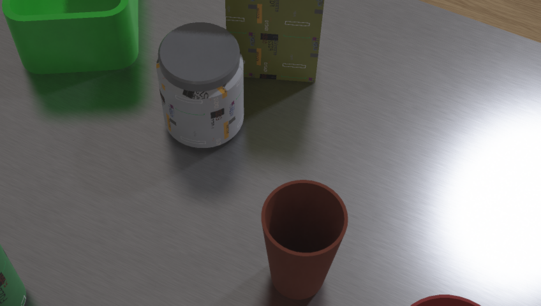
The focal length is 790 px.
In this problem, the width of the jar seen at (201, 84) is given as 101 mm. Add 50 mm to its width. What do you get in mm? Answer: 151 mm.
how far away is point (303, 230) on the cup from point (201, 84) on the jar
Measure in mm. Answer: About 205 mm.
